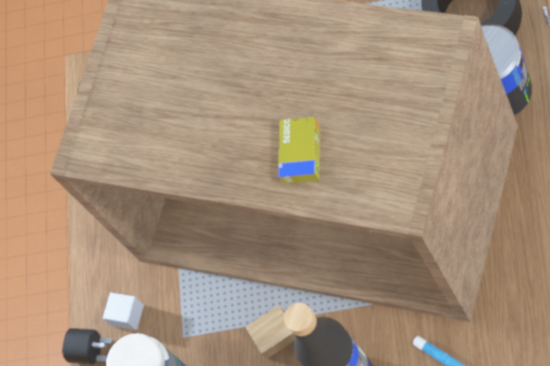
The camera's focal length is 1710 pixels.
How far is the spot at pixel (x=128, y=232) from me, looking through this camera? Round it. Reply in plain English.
The spot at pixel (x=128, y=232) is at a depth of 201 cm.
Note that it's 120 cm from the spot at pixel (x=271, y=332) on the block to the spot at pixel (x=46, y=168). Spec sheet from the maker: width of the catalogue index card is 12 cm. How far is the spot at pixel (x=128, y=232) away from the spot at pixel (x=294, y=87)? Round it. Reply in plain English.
The Euclidean distance from the spot at pixel (x=128, y=232) to the spot at pixel (x=294, y=87) measures 33 cm.
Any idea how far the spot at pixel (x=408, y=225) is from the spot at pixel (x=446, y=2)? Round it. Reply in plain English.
The segment joining the spot at pixel (x=408, y=225) and the spot at pixel (x=446, y=2) has a length of 48 cm.
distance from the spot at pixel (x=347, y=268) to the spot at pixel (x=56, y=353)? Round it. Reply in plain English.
Measured in 3D, the distance from the spot at pixel (x=347, y=268) to the spot at pixel (x=56, y=353) is 108 cm.
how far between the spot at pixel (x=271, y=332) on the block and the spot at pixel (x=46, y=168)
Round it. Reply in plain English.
A straight line from the spot at pixel (x=271, y=332) on the block to the spot at pixel (x=46, y=168) would be 120 cm long.
